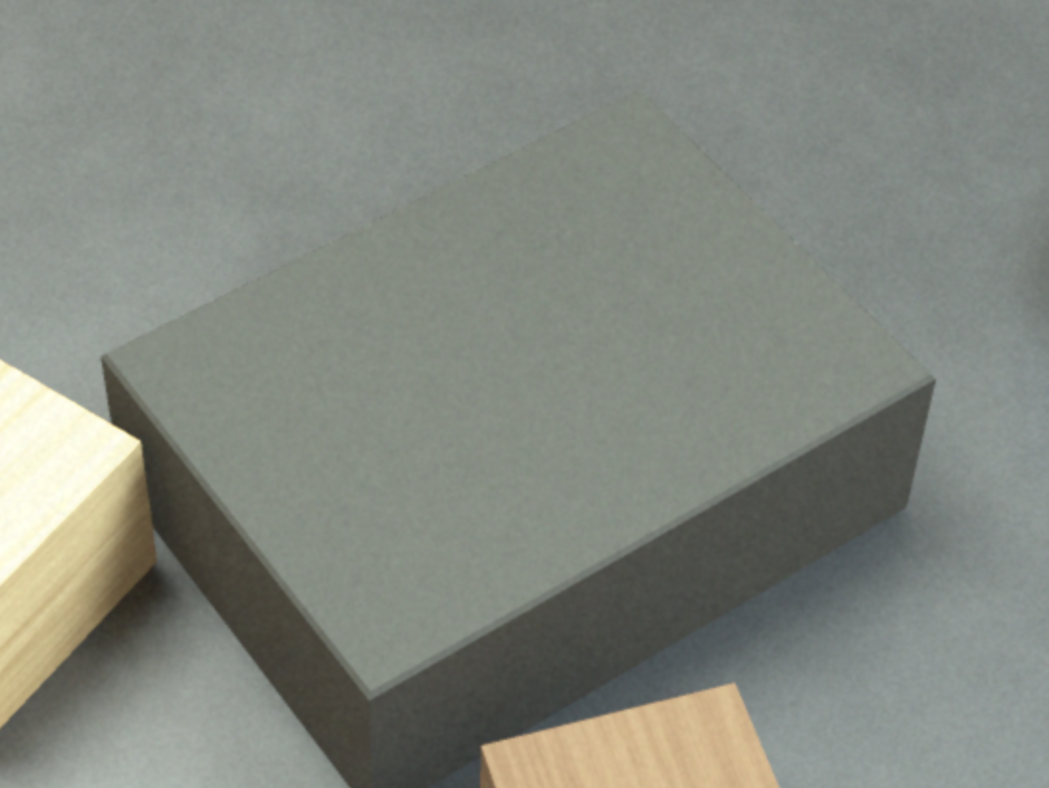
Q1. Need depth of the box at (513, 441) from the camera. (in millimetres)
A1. 422

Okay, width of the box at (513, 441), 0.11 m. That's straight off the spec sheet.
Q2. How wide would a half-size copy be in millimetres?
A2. 55

